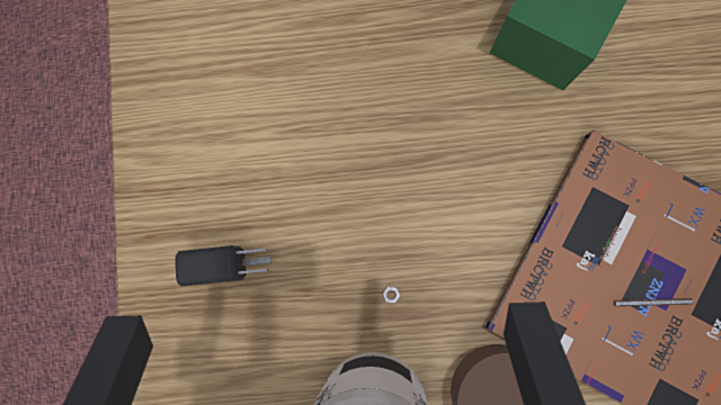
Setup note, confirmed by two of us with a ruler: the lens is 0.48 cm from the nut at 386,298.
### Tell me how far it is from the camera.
That 0.48 cm doesn't fit this picture. I'd estimate 34.6 cm.

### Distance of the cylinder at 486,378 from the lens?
30.9 cm

